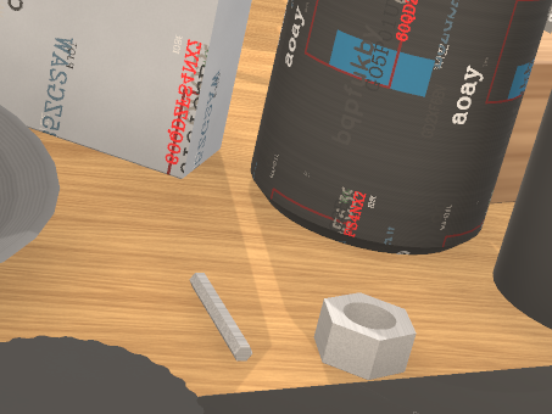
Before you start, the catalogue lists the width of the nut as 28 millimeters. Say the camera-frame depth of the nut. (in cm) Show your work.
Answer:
Physical span = 2.8 cm (from the question)
Edges: (319, 321), (410, 351)
Span in the image = √((410 − 319)² + (351 − 321)²) = 96 px
Focal length ≈ 1410 px
Distance = focal length × physical span ÷ span in the image = 1410 × 2.8 ÷ 96 = 41.1 cm
